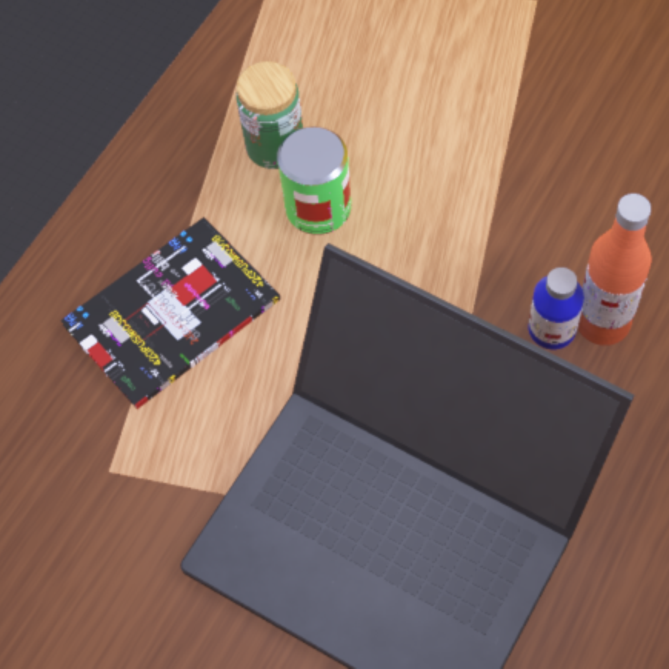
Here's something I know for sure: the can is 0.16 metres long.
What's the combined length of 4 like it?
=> 0.64 metres
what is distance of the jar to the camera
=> 1.85 metres
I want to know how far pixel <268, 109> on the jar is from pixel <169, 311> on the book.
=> 0.31 metres
